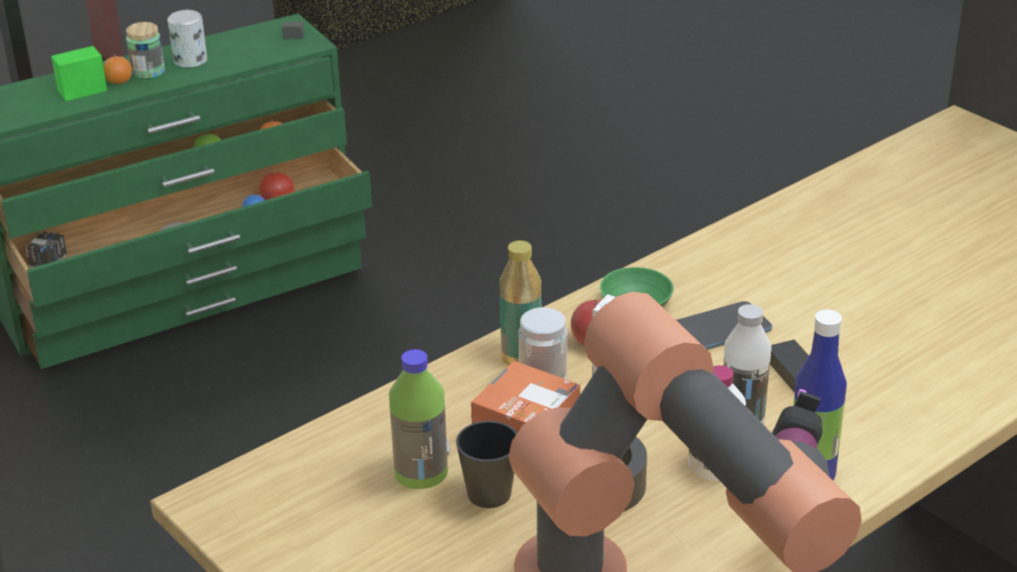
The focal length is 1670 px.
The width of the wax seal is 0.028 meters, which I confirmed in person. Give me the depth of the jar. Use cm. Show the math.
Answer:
Physical size ≈ 6.1 cm
Opposite edges: (519, 343), (566, 343)
Size in the image = 566 − 519 = 47 px
Depth = focal length × physical size / size in the image = 1670 × 6.1 / 47 = 216.7 cm
